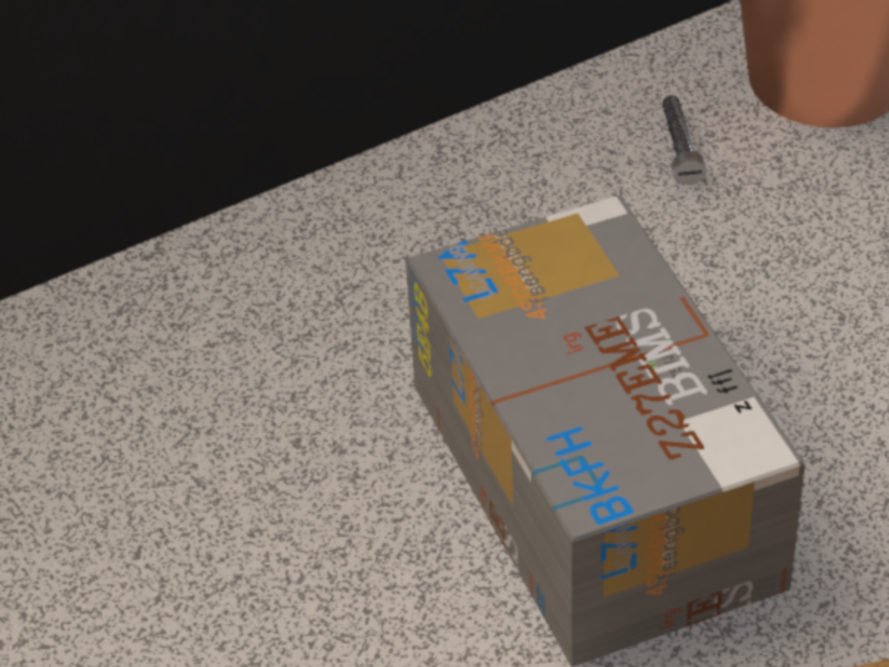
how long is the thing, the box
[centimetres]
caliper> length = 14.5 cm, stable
It's 14.5 cm long.

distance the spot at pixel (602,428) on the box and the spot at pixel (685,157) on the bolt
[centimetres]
Straight line: 19.2 cm.

